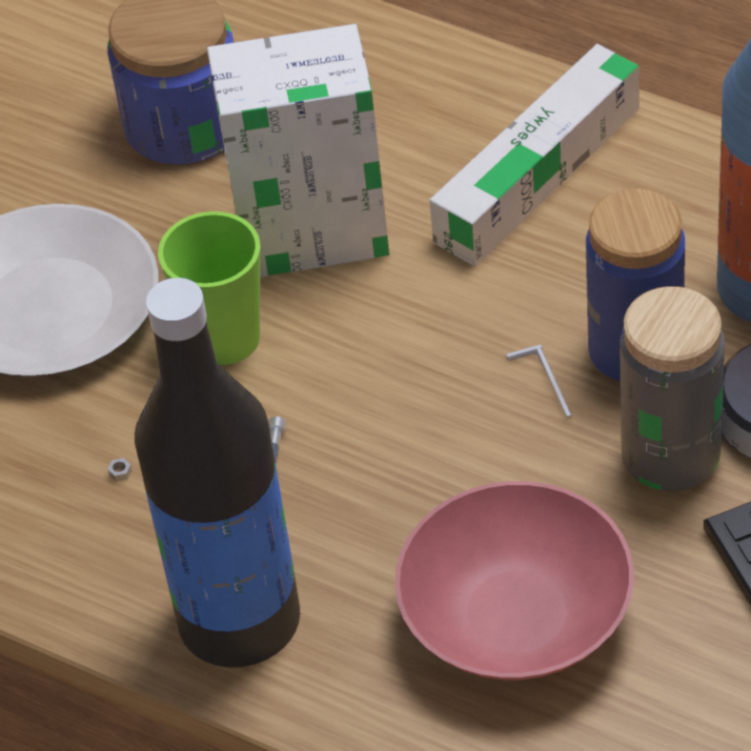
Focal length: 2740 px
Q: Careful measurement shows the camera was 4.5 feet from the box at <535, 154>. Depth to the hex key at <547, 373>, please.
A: 4.3 feet
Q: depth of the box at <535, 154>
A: 4.5 feet
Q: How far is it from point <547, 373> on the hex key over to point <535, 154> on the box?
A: 0.4 feet
